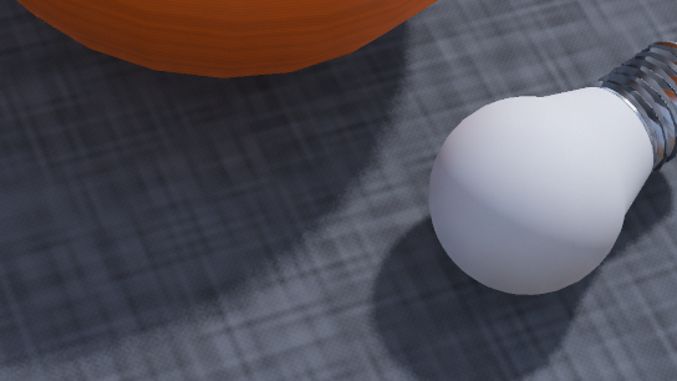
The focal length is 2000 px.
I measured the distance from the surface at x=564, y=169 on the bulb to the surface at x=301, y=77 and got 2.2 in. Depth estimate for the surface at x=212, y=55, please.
Roughly 10.9 in
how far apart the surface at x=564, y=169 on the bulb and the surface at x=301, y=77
2.2 in
